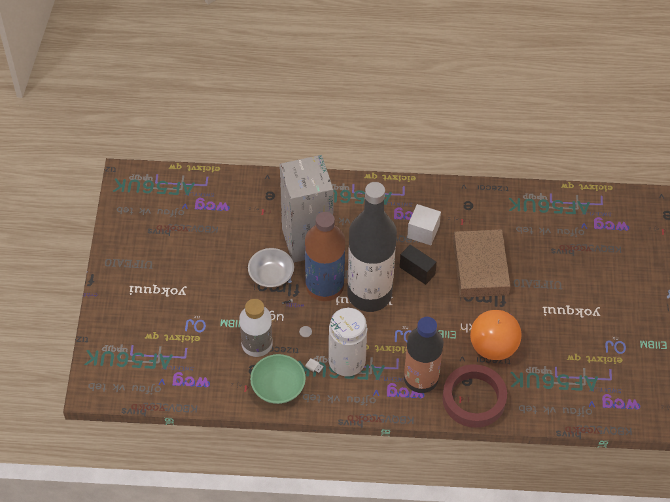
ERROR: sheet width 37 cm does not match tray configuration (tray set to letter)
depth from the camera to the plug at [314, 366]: 250 cm
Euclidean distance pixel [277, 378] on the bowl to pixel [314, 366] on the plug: 6 cm
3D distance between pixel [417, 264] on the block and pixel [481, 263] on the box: 11 cm
